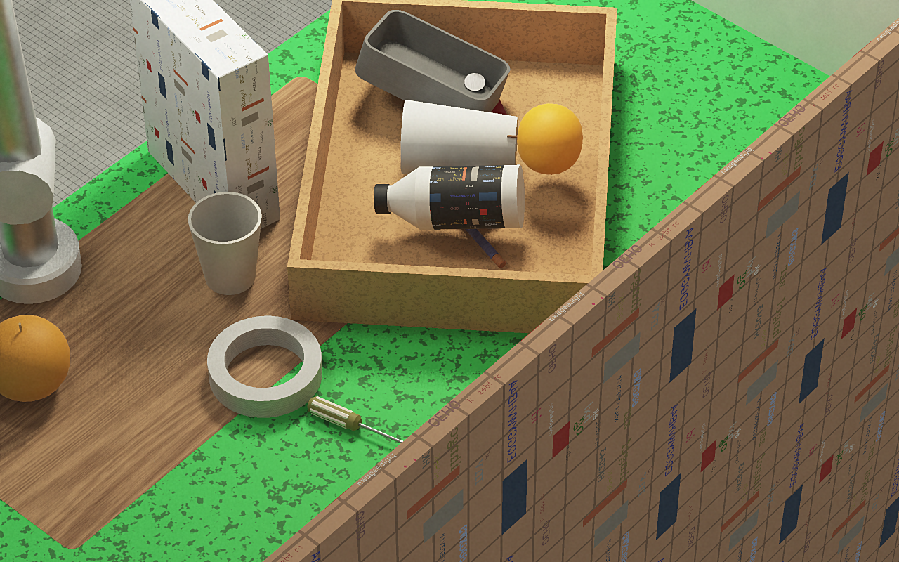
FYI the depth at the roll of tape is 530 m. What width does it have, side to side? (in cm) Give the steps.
530 m can't be right, so I'll go by the picture.
Distance ~ 248.4 cm
Edges: (208, 367), (322, 367)
Apparent span = 322 - 208 = 114 px
Focal length ~ 2630 px
True span = distance * apparent span / focal length = 248.4 * 114 / 2630 = 10.8 cm
